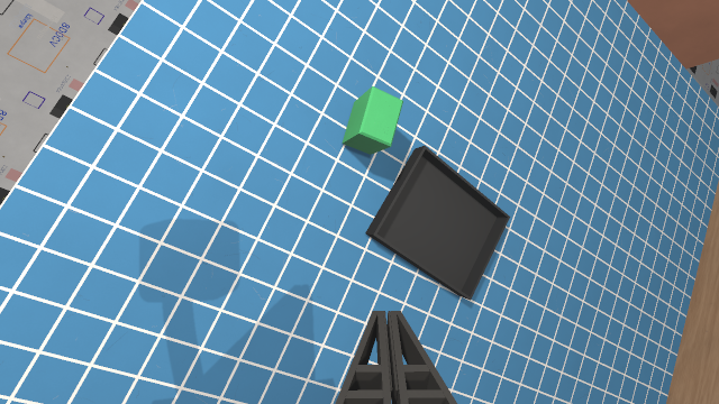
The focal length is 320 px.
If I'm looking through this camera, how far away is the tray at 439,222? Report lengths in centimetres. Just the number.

27.6

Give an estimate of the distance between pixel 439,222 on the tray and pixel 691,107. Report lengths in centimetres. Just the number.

44.3

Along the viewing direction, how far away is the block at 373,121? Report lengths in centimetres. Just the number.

21.5

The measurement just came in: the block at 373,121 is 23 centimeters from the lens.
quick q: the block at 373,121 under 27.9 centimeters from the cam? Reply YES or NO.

YES

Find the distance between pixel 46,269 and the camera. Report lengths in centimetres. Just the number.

19.3

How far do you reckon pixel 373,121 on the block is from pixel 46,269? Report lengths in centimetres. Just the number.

22.7

